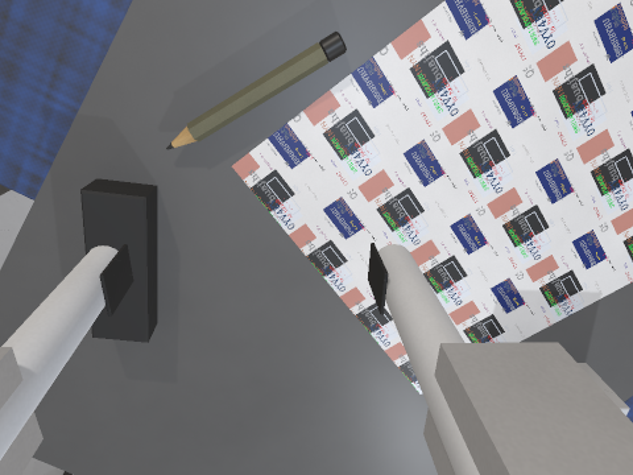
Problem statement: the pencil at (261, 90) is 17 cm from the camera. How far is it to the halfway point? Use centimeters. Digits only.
8.5

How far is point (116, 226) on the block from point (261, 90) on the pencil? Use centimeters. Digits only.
8.5

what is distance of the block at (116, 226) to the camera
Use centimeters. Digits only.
17.8

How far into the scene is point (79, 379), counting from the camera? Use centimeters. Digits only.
23.4

